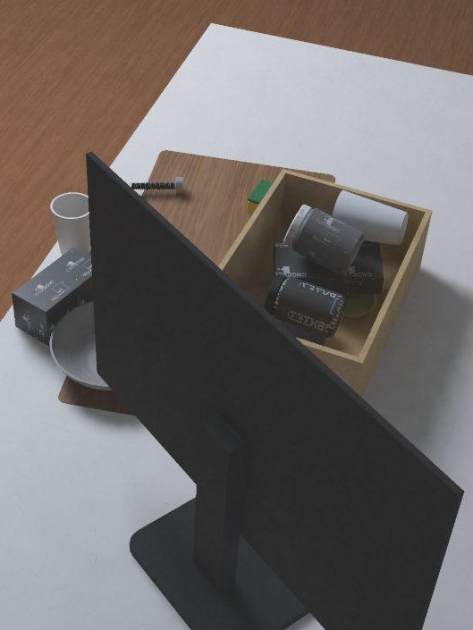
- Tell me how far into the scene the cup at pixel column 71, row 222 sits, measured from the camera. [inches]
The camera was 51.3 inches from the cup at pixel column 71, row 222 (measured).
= 51.3
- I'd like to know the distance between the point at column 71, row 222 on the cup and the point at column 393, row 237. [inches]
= 15
